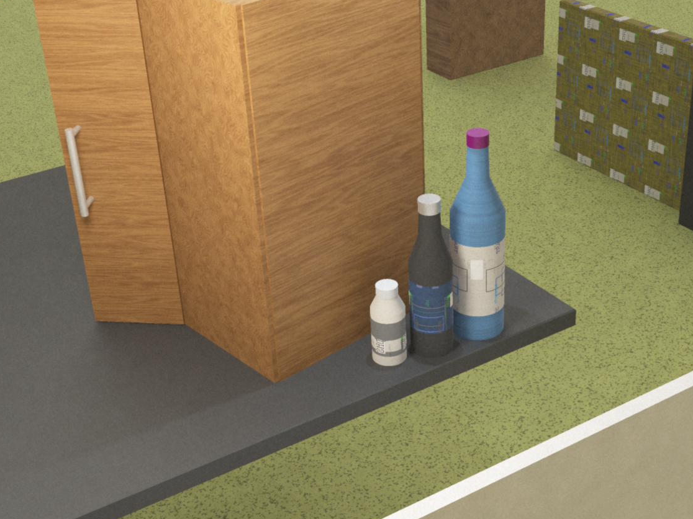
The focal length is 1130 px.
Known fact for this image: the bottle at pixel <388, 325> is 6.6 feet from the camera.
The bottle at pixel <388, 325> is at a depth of 6.6 feet.
